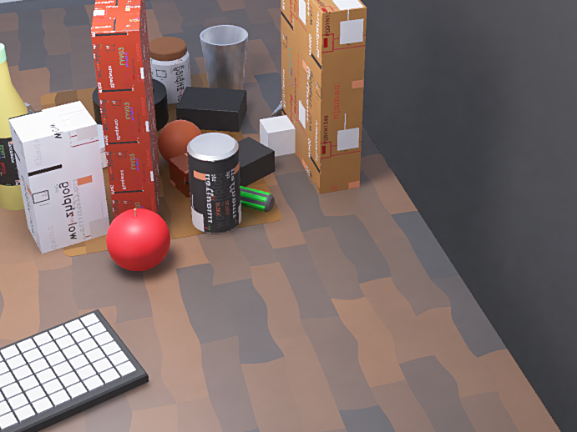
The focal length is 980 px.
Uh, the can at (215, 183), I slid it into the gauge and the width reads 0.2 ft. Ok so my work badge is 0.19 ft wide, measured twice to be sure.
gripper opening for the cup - 0.2 ft
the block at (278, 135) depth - 4.6 ft
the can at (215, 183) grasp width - 0.2 ft
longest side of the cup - 0.3 ft
